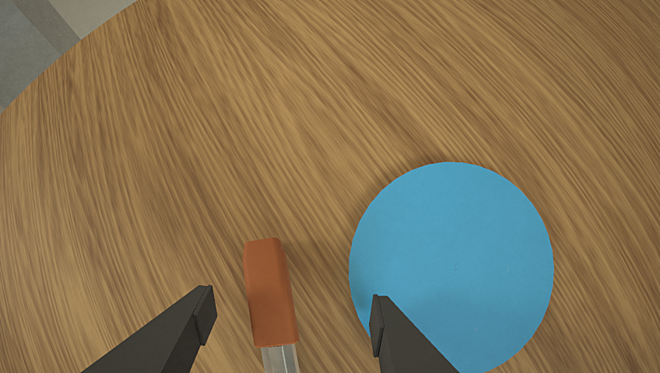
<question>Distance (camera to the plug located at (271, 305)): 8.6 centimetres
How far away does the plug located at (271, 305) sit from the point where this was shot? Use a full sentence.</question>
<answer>The plug located at (271, 305) sits 8.6 centimetres from the camera.</answer>
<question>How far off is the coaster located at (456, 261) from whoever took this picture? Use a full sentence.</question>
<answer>The depth at the coaster located at (456, 261) is 9.3 centimetres.</answer>
